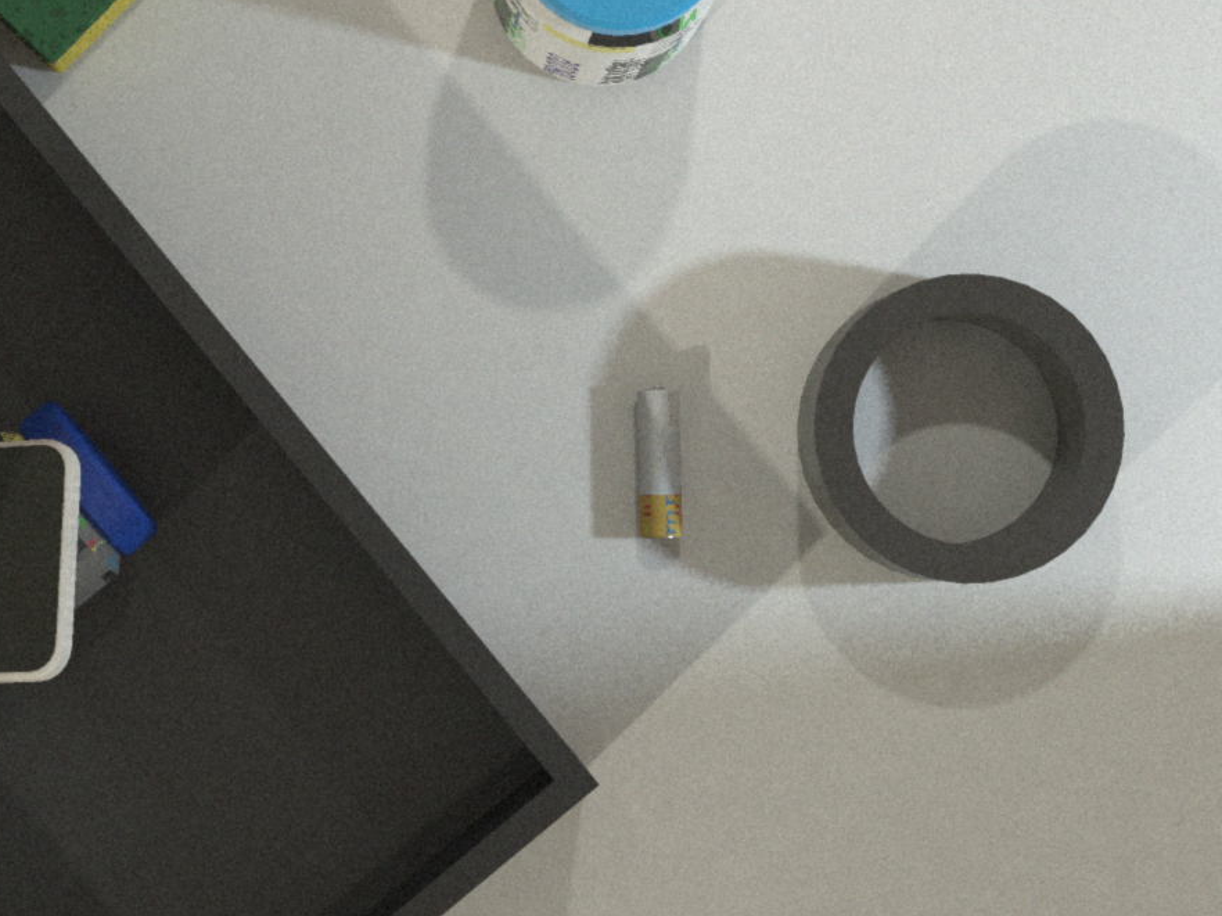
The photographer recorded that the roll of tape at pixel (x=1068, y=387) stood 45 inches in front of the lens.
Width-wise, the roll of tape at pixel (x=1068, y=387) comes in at 4.1 inches.
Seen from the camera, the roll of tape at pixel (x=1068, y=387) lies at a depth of 45 inches.
